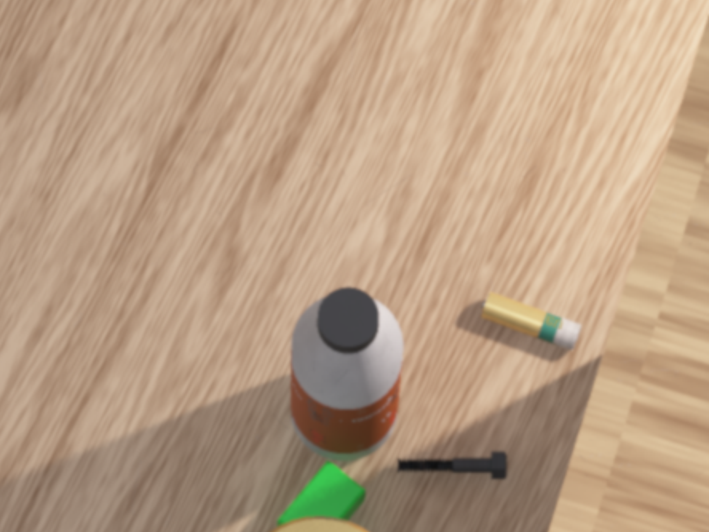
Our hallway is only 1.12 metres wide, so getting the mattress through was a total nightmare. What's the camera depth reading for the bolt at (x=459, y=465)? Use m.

2.88

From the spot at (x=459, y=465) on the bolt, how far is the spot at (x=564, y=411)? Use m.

0.06

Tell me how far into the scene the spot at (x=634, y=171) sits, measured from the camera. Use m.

2.93

